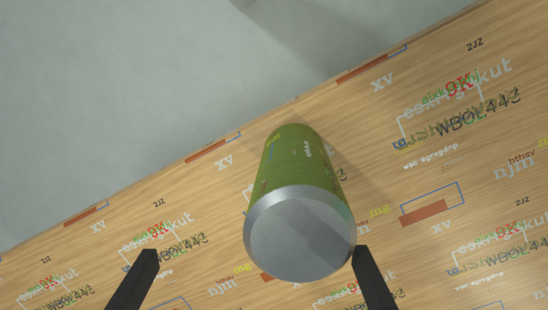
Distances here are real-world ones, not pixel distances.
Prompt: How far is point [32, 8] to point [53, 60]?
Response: 139 mm.

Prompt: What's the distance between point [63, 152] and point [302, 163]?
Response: 1049 mm.

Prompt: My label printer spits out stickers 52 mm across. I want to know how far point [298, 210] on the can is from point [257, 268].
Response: 202 mm.

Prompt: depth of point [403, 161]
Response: 253 mm.

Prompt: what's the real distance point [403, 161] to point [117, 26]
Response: 858 mm.

